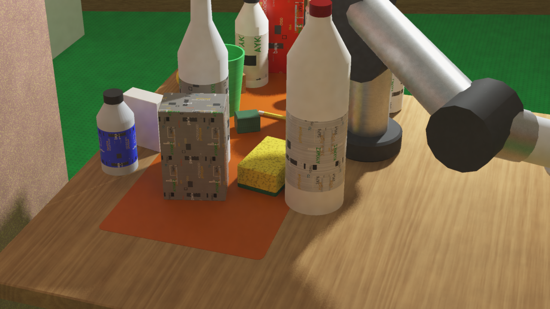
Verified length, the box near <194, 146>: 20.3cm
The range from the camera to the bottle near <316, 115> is 151.7cm.
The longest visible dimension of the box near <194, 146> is 20.3cm.
